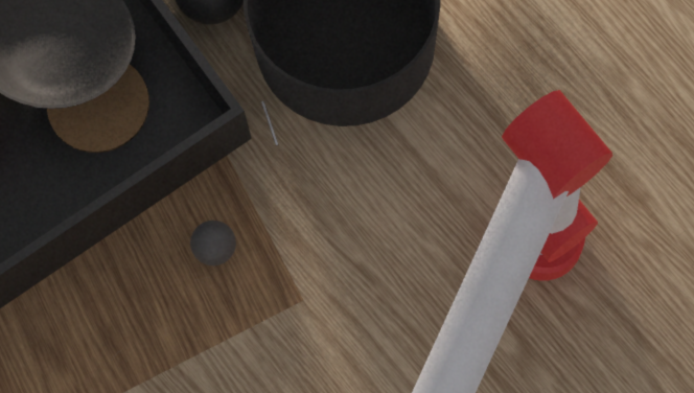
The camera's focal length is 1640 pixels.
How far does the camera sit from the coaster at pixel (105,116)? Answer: ~1.48 m
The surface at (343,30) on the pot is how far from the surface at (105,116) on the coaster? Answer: ~0.23 m
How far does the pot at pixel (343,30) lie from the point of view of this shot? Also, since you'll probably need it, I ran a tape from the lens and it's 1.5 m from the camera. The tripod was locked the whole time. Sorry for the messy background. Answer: 1.5 m
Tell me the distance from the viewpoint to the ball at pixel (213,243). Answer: ~1.41 m
